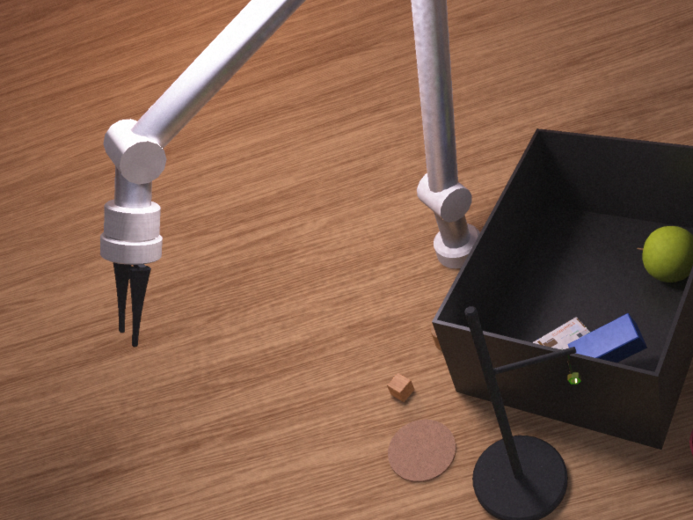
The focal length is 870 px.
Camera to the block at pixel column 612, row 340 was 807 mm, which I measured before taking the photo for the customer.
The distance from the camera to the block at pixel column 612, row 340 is 807 mm.
